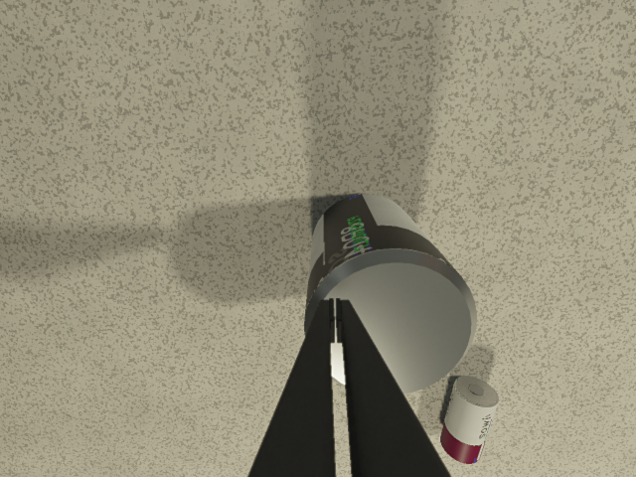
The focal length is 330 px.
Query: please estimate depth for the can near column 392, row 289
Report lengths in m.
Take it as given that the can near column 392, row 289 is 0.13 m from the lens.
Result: 0.13
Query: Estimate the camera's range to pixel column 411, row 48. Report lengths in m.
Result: 0.196
